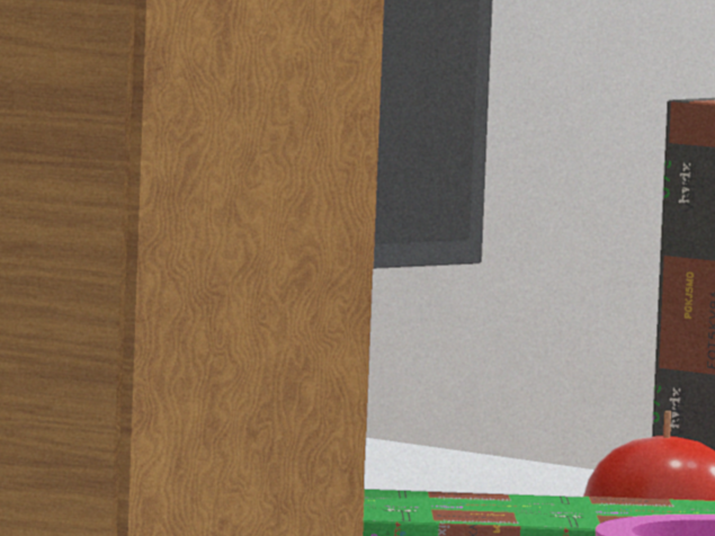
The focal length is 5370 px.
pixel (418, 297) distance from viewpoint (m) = 4.69
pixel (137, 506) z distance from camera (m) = 1.77
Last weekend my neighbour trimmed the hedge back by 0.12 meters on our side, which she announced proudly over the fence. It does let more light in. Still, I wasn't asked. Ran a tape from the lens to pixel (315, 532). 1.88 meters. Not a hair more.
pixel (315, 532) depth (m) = 1.88
